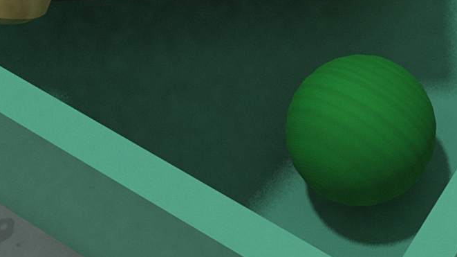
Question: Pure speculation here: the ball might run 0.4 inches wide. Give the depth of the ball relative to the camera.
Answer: 10.7 inches

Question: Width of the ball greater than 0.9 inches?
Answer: Yes

